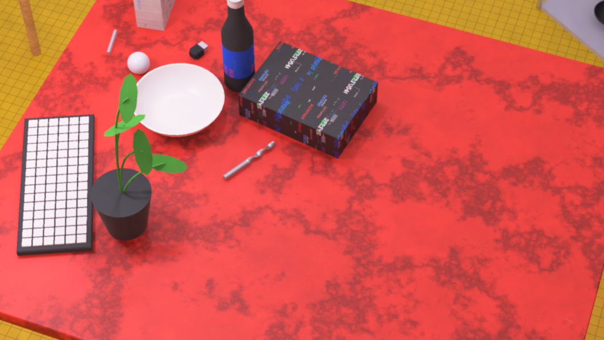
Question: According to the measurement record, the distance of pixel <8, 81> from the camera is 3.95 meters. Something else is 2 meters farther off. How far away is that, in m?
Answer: 5.95

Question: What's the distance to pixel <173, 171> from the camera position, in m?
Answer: 2.36

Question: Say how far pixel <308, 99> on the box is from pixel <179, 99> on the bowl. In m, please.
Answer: 0.27

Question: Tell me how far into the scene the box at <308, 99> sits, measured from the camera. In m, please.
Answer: 2.57

